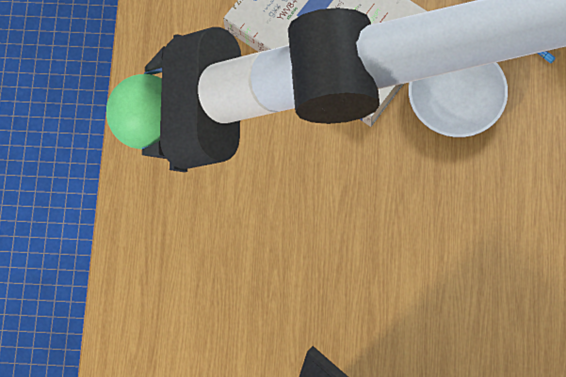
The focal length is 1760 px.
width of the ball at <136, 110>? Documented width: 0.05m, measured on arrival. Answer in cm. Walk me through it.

Real size ≈ 5.0 cm (your figure)
So the width is 5.0 cm.
